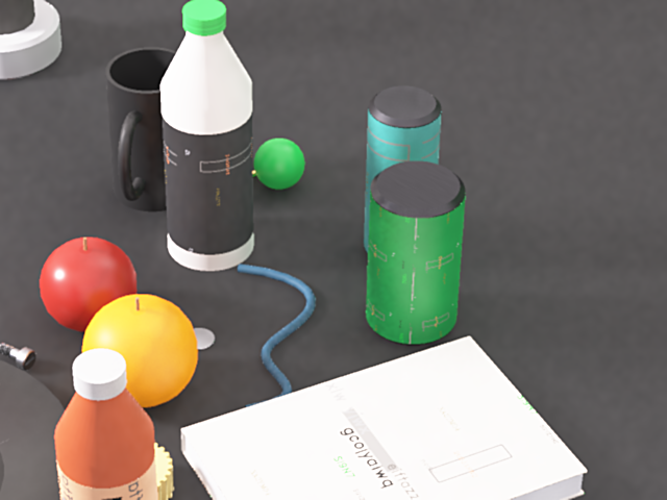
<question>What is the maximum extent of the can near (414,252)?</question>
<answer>approx. 0.13 m</answer>
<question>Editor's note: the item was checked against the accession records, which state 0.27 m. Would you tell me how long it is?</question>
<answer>0.27 m</answer>
